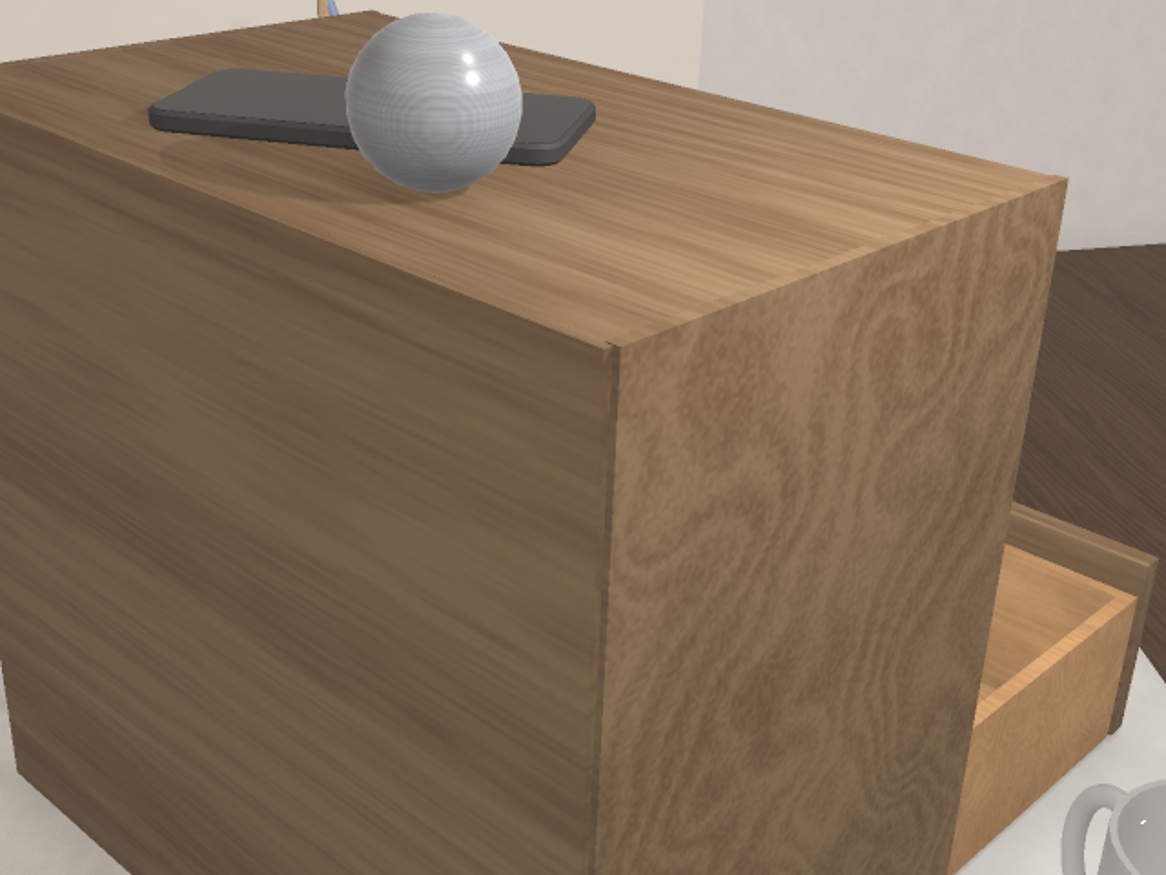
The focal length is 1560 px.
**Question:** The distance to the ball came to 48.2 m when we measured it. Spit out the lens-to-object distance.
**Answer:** That 48.2 m doesn't fit this picture. I'd estimate 48.2 cm.

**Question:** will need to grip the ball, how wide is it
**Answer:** 5.5 cm

